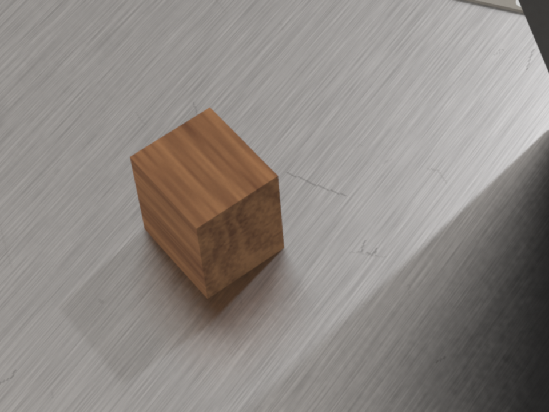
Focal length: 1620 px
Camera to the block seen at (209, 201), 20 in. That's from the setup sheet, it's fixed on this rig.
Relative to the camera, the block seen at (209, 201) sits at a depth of 20 in.
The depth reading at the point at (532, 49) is 23 in.
